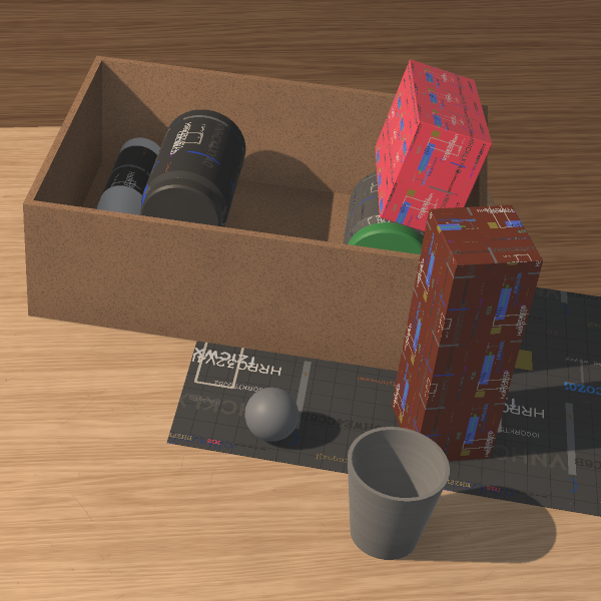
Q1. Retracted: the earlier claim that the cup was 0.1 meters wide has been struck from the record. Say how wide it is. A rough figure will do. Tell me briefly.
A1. Roughly 0.07 meters.

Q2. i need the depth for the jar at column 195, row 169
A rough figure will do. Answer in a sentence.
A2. Its depth is about 1.14 meters.

